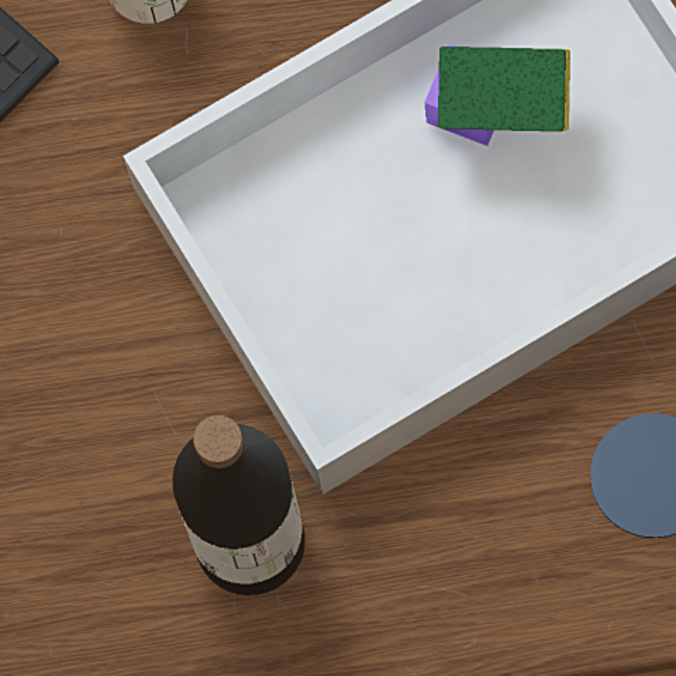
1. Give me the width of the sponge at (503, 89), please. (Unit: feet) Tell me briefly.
Somewhere near 0.2 ft.
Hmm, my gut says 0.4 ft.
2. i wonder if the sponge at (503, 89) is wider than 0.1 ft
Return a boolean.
True
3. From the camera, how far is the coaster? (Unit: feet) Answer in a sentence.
I'd say 10.2 ft.
